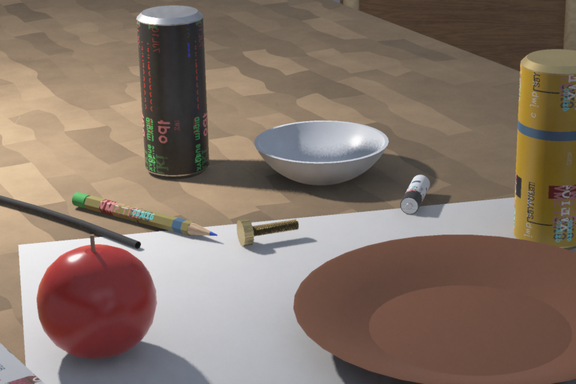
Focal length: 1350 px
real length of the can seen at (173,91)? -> roughly 140 millimeters
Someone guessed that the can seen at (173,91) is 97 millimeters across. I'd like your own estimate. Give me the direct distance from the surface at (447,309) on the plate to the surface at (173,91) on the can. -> roughly 330 millimeters
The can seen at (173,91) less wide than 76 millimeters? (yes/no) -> yes
